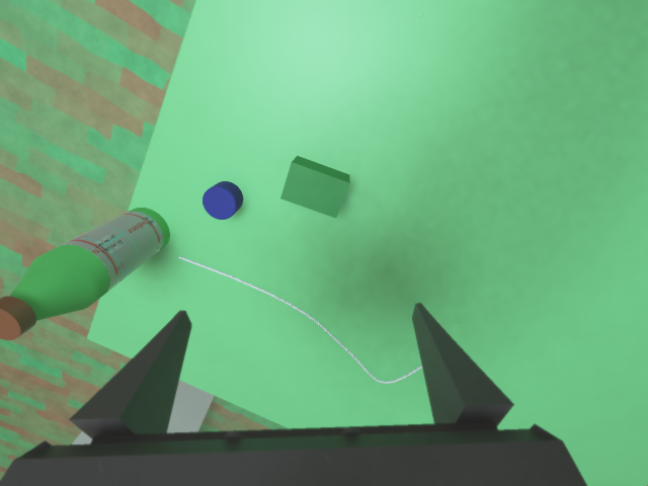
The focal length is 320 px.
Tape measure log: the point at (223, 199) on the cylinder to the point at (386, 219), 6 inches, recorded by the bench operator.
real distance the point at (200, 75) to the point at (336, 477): 12 inches
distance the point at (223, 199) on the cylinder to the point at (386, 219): 6 inches
